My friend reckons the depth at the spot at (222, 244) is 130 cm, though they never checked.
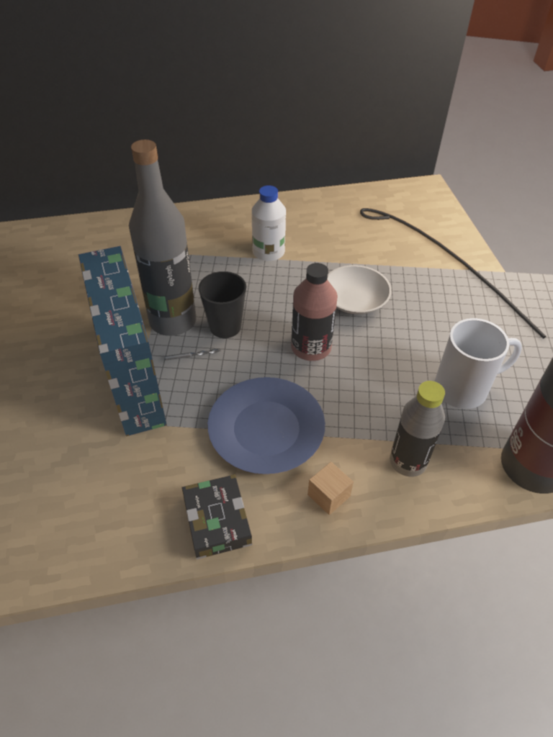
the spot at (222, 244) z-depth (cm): 110.7
